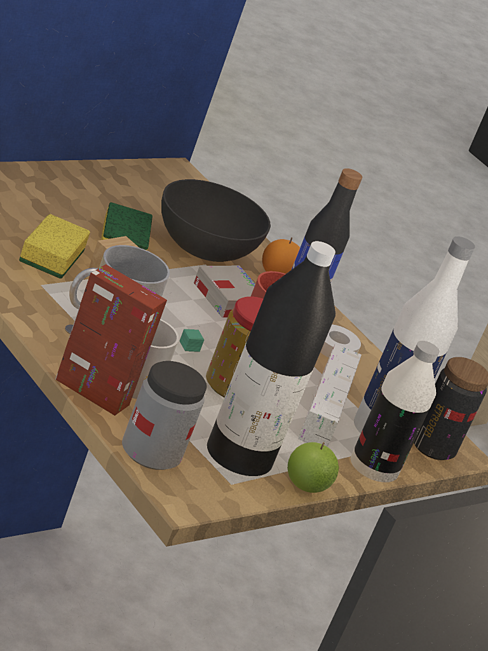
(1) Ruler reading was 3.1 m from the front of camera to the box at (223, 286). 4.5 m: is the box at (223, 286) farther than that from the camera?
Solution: nope
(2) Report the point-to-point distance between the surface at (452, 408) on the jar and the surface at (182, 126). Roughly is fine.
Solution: 0.9 m
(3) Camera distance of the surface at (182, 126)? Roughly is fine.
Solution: 3.5 m
